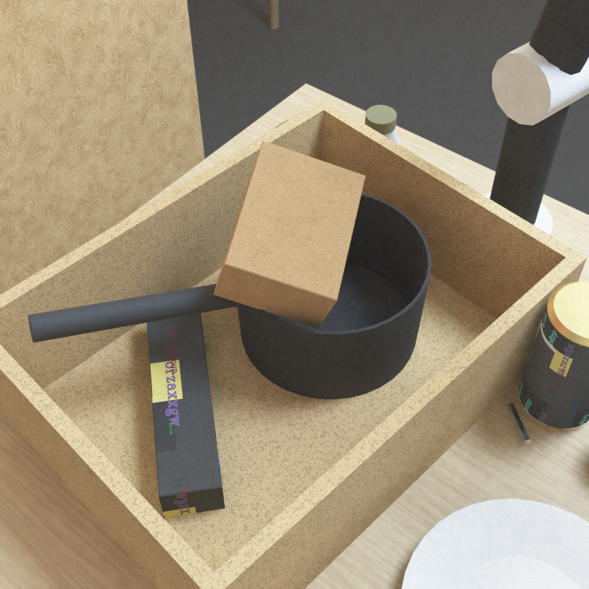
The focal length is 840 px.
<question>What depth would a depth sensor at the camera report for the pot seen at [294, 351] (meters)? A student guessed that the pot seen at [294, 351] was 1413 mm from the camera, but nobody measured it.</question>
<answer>About 0.685 m from the camera.</answer>
